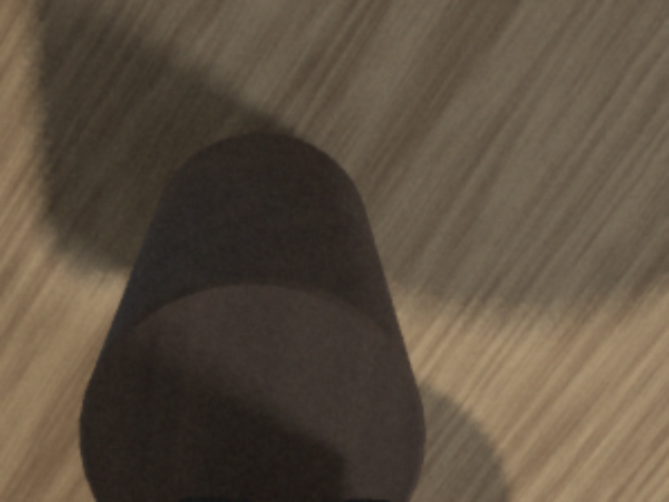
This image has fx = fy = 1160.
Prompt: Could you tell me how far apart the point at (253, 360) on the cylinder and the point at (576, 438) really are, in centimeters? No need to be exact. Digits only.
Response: 10

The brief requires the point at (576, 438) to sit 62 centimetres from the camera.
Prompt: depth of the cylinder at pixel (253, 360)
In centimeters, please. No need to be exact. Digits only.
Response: 12

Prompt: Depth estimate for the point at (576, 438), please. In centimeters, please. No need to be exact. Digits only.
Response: 20

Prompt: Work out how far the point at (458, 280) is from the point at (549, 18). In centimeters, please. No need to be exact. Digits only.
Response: 4

